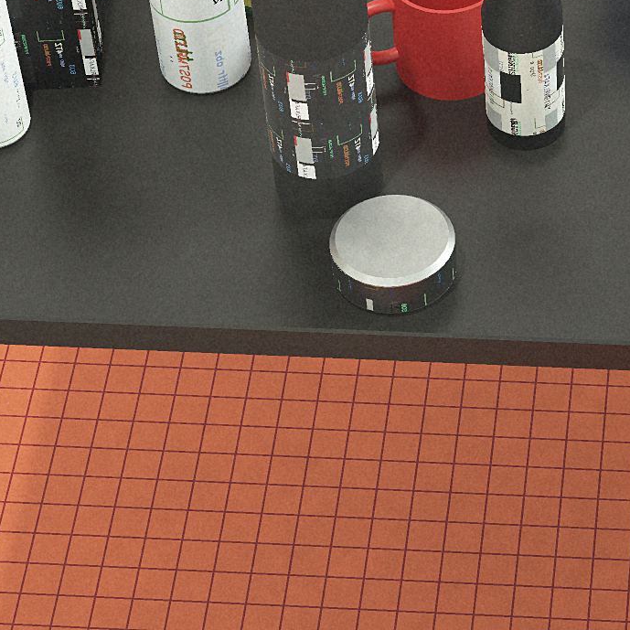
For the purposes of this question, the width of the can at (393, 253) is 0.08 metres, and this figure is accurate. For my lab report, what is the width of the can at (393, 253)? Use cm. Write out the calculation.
True size = 8.0 cm (your figure)
Answer: 8.0 cm
